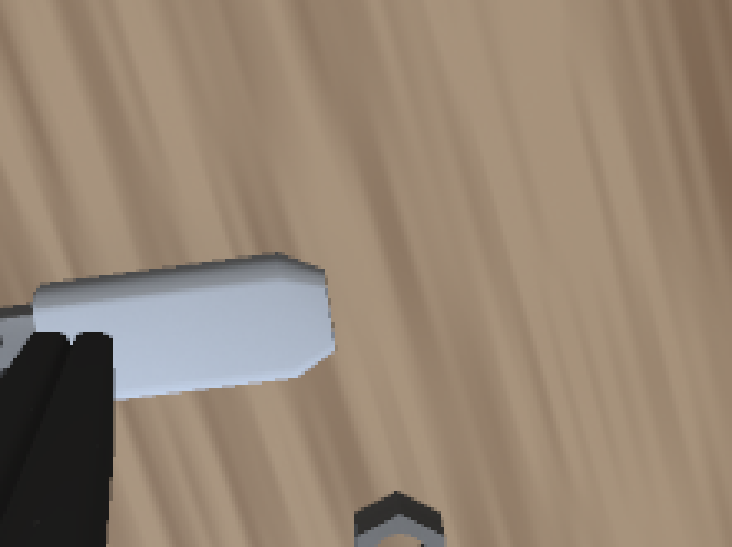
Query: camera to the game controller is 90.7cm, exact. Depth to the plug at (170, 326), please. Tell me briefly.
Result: The depth is 17.1cm.
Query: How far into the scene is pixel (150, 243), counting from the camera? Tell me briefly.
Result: 17.4cm.
